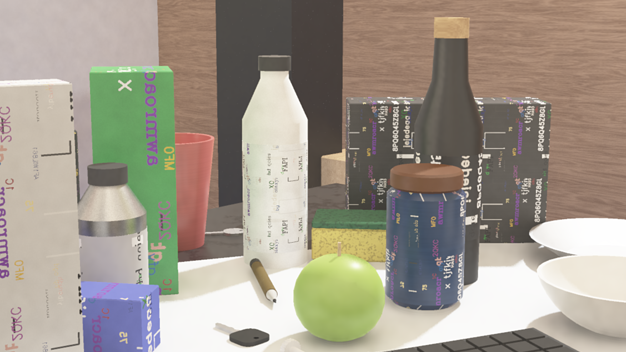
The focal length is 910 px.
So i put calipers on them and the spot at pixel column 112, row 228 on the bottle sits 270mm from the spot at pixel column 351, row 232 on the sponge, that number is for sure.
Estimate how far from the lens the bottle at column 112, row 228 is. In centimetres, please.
68.7 cm
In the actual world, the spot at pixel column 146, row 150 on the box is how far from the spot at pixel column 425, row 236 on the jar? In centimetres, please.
24 cm
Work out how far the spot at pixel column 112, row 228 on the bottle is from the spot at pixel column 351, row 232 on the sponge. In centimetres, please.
27 cm
